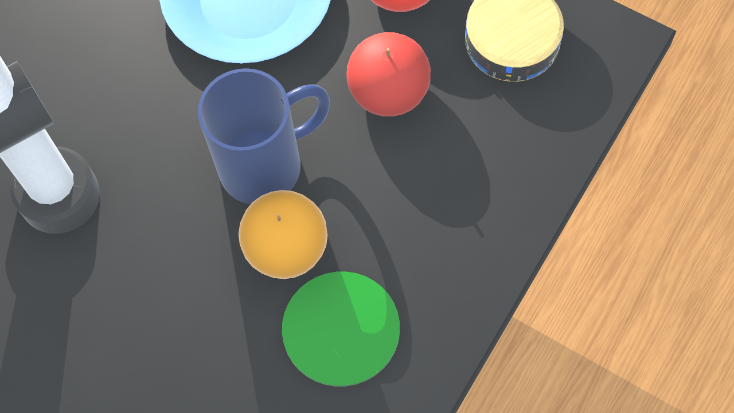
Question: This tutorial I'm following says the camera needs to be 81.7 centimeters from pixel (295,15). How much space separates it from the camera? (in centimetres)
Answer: roughly 111.5 centimeters

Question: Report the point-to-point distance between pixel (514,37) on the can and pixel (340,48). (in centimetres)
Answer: roughly 15.7 centimeters

